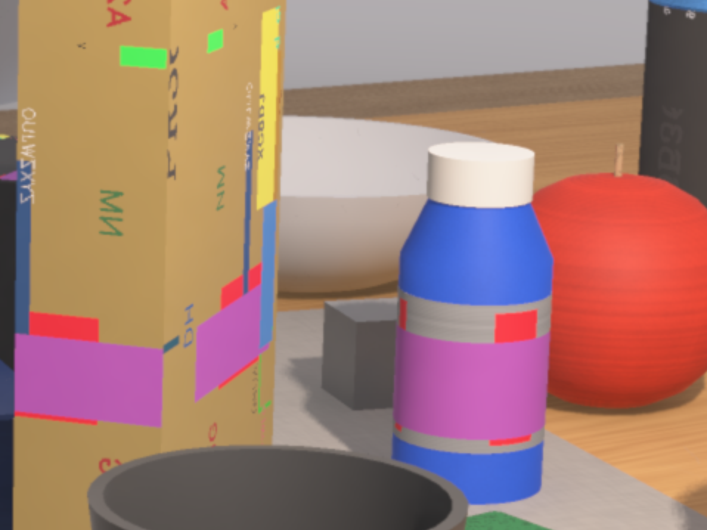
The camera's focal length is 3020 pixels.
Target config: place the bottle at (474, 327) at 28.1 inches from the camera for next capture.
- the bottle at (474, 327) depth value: 33.2 inches
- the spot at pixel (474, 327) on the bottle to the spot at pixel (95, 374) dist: 6 inches
